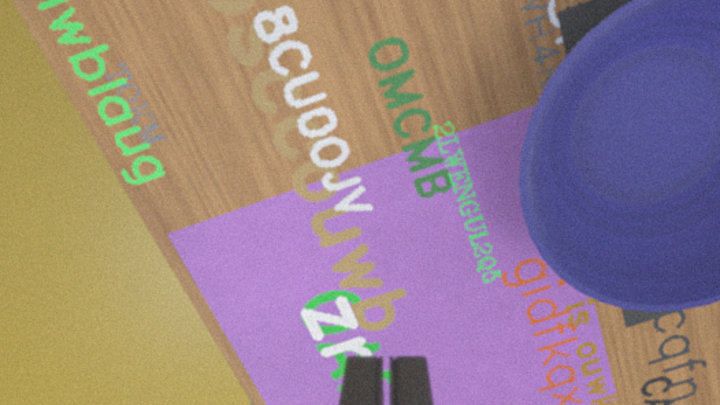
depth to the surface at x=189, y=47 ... 22.3 centimetres.
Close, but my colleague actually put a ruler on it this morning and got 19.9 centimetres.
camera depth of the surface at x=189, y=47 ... 19.9 centimetres.
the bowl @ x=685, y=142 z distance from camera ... 21.3 centimetres.
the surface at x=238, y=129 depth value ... 21.1 centimetres.
